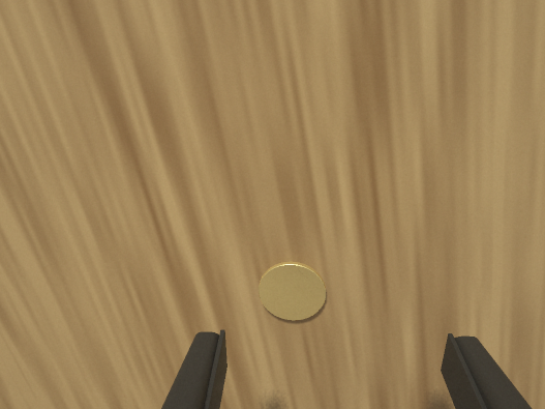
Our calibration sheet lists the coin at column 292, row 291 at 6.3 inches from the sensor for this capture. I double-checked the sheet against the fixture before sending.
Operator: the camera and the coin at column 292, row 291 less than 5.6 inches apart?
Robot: no
